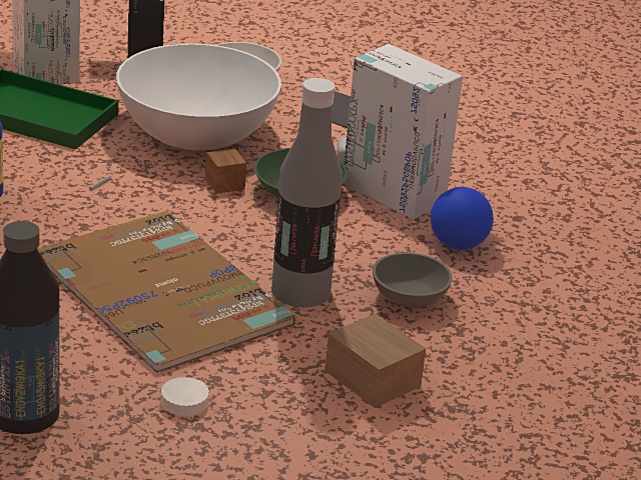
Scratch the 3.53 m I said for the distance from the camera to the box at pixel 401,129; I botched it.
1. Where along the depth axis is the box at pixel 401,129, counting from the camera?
1.85 m
